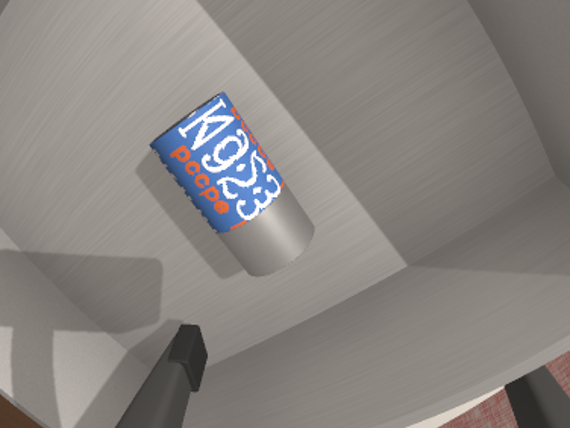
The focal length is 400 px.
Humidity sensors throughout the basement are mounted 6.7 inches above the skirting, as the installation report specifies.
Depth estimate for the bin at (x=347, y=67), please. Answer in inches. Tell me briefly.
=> Depth: 4.3 inches.
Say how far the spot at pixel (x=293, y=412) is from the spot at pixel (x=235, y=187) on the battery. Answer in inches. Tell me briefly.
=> The distance is about 3 inches.
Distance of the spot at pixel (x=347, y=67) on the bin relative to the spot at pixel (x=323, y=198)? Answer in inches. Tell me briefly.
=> approx 1.7 inches
